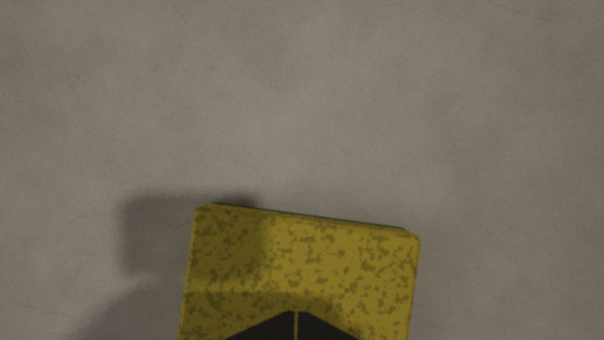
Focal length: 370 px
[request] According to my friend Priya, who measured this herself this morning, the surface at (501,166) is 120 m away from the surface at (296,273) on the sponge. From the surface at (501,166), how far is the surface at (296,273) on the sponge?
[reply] About 119 mm, going by the photo. Is 120 m a typo?
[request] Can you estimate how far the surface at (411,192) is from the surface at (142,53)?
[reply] 157 mm
